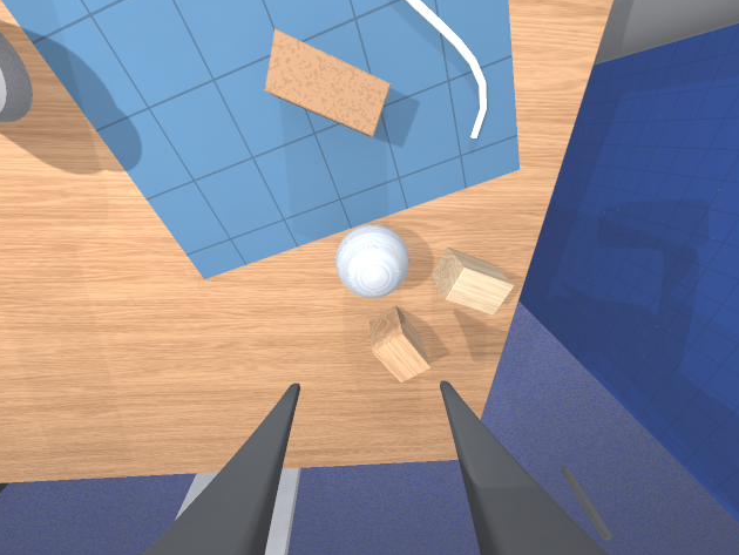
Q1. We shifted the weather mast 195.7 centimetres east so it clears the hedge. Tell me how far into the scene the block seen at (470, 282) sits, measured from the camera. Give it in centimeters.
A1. 20.7 centimetres.

